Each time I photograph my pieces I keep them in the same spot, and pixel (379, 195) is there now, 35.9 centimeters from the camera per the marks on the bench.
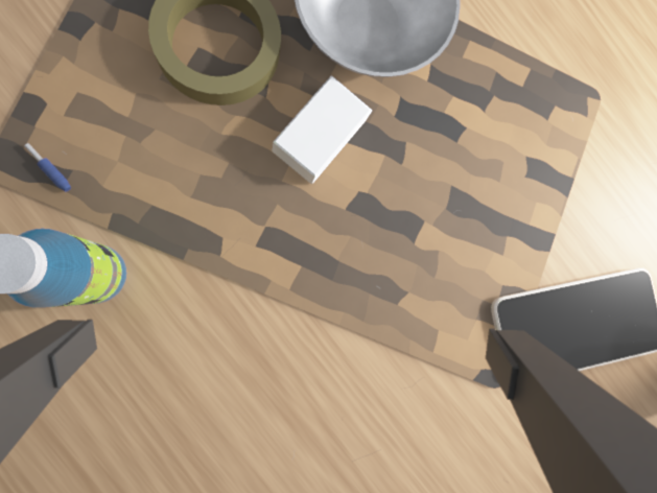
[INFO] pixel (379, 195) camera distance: 35.9 centimeters
